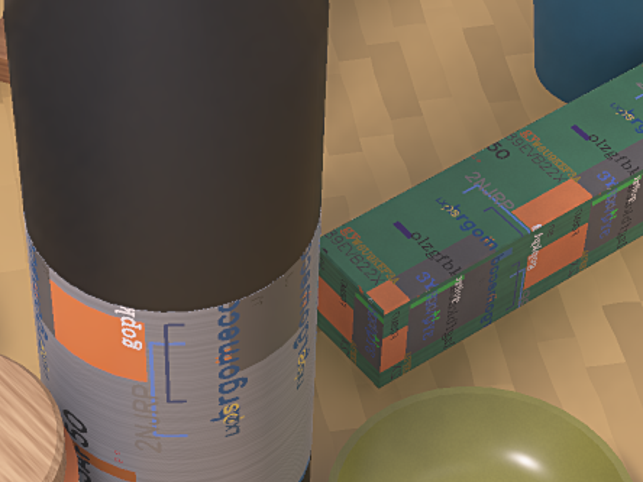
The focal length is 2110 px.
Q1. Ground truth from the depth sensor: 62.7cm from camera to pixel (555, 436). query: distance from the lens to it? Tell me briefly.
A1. It's 62.7cm away.

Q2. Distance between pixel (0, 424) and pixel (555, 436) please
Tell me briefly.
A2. It comes to 18.1cm.

